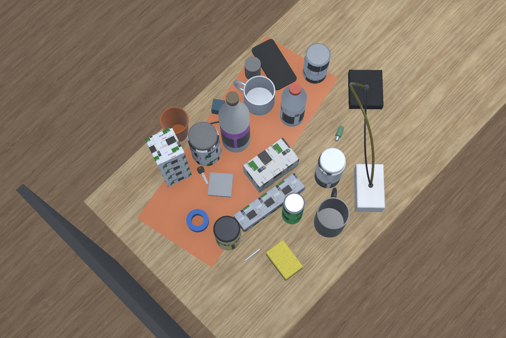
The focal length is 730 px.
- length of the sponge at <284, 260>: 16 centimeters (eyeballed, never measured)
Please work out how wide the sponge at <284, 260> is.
roughly 6 centimeters
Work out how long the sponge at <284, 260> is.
roughly 9 centimeters
